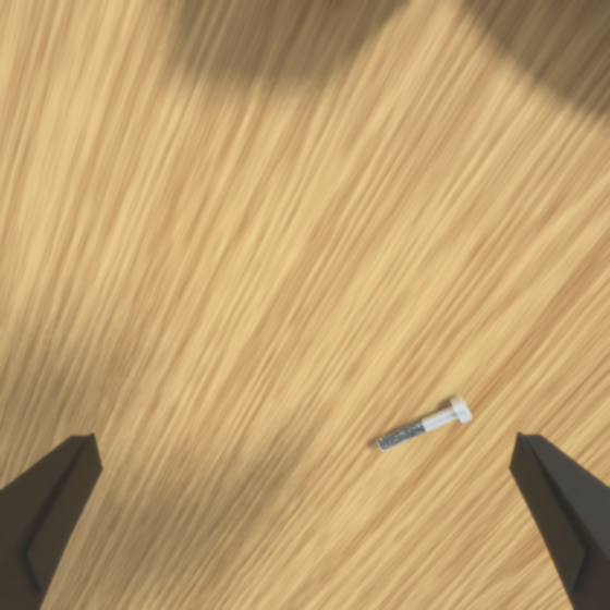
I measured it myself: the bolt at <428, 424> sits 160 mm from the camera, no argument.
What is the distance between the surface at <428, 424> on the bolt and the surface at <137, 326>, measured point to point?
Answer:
It comes to 96 mm.
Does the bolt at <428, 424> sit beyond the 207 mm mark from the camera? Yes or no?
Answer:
No.
